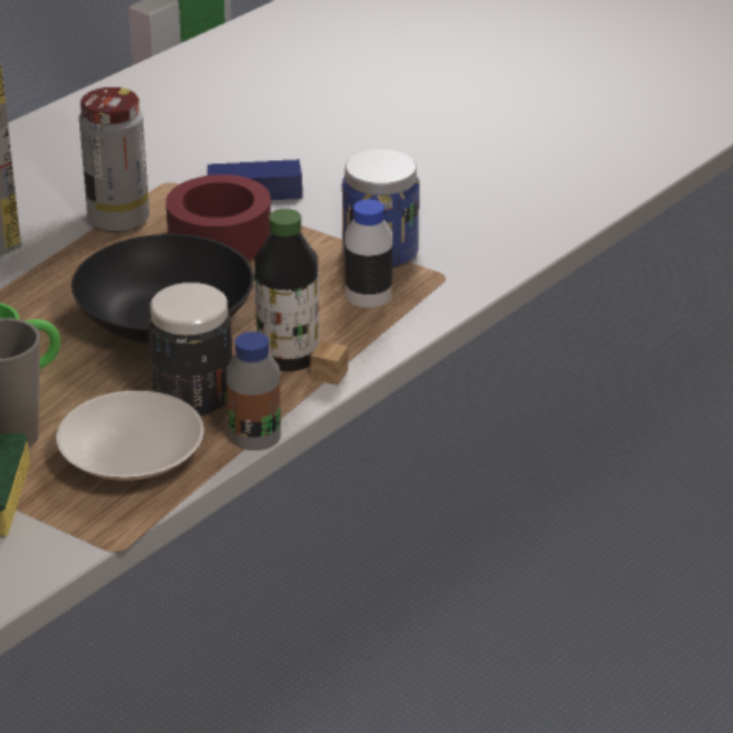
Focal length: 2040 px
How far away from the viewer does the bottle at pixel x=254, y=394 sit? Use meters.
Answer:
Around 1.82 meters.
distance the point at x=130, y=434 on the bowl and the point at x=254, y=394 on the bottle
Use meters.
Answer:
Around 0.13 meters.
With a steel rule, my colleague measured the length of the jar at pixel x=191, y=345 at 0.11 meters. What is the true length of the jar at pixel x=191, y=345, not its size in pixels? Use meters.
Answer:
0.11 meters.
